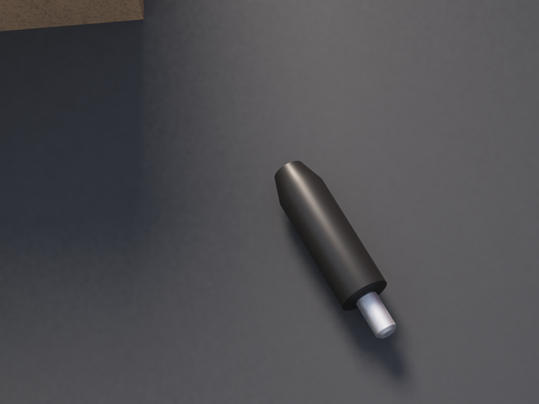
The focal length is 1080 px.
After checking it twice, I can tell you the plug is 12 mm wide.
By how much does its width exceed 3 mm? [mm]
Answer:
It works out to 9 mm.
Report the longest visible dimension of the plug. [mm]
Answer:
50 mm.
